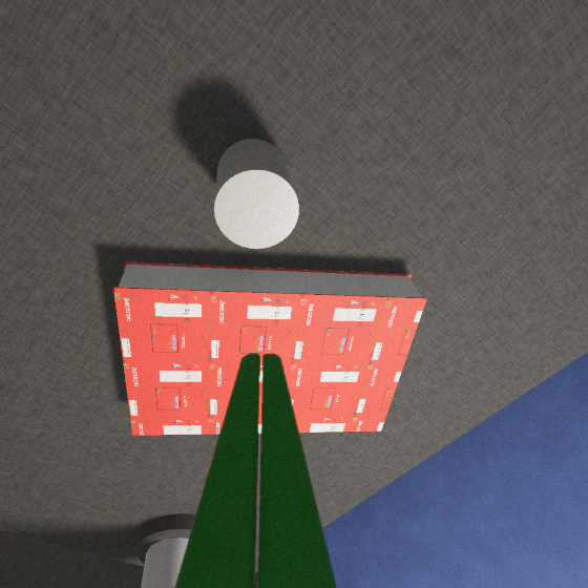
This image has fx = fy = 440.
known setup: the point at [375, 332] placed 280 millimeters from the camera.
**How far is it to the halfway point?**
140 millimeters

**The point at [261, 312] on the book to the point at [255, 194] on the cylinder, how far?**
84 millimeters

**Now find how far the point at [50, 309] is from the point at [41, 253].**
40 millimeters

